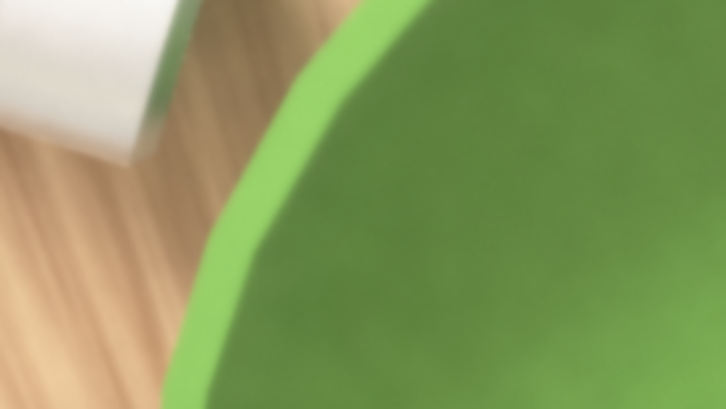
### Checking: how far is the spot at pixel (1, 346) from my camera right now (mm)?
148 millimetres

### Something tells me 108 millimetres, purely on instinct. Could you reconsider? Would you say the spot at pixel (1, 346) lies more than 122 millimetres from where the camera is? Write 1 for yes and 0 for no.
1

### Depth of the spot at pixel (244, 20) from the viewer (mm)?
130 millimetres

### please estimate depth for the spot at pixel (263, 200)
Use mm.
94 millimetres

